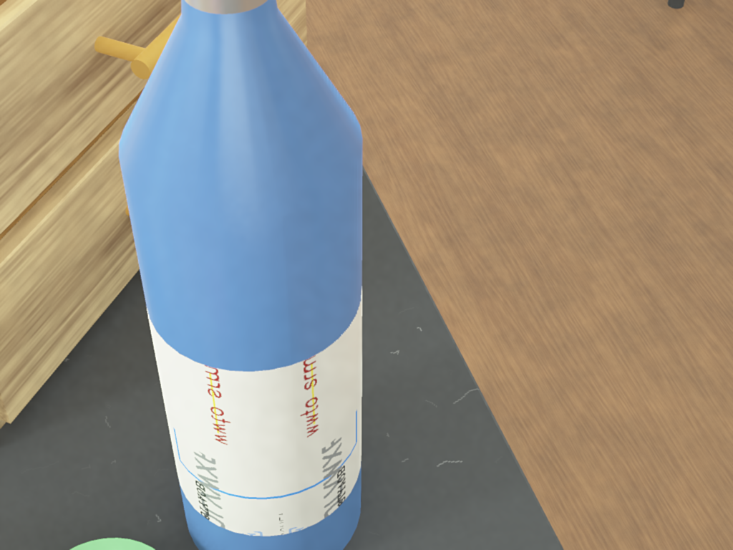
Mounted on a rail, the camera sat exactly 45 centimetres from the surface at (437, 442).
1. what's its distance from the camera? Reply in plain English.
The depth is 45 centimetres.
